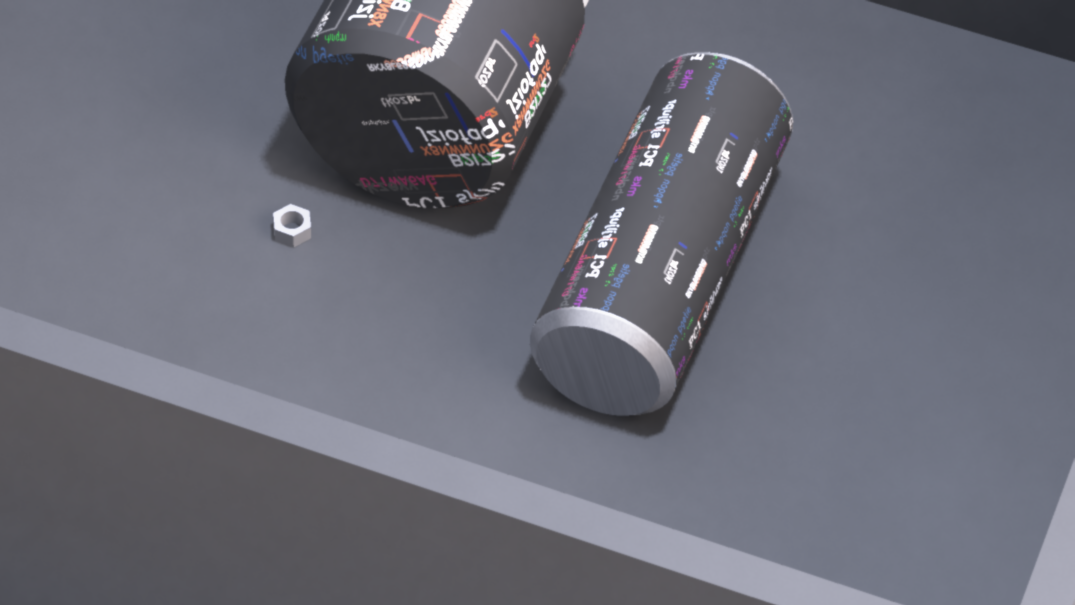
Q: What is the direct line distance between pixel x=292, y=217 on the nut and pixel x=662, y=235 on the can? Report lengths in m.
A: Just about 0.15 metres.
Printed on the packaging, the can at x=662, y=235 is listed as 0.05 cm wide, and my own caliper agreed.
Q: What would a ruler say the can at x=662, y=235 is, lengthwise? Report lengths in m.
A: About 0.14 metres, I think.
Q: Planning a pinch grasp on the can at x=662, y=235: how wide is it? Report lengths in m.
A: I think there's been a mix-up: it looks like 0.05 metres, not 0.05 cm.
